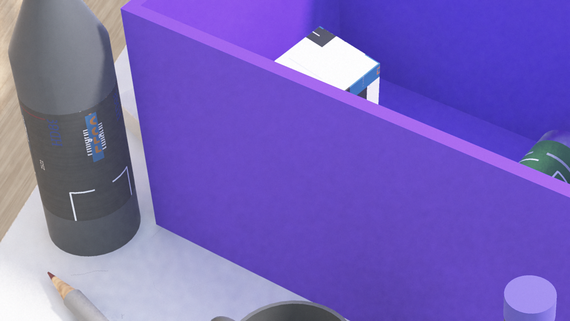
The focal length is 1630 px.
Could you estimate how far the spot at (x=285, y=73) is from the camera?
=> 1.118 meters
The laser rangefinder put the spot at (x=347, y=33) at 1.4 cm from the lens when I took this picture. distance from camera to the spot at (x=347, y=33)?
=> Roughly 1.441 meters. The 1.4 cm figure must have the wrong number or unit.
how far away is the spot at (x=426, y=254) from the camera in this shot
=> 1.134 meters
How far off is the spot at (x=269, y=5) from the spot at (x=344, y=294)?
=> 0.257 meters
